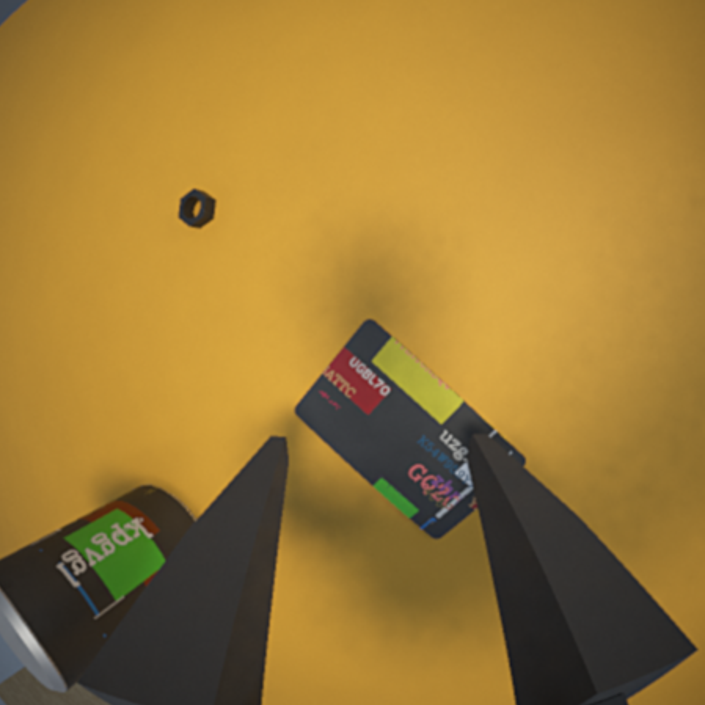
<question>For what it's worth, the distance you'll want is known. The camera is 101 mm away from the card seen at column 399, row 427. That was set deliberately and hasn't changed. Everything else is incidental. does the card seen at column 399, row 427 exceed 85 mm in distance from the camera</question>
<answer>yes</answer>
